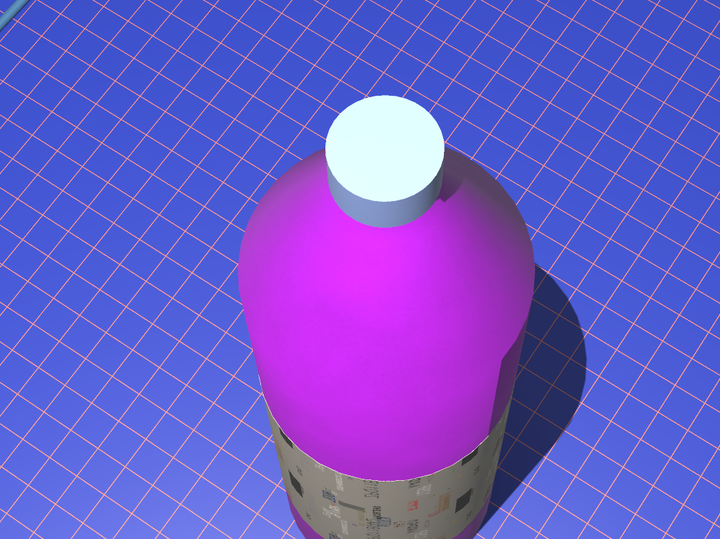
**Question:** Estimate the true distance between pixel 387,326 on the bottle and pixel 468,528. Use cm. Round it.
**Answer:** About 23 centimeters.

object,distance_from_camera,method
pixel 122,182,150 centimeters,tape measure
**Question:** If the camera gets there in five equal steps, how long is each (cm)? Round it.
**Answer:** 30 centimeters.

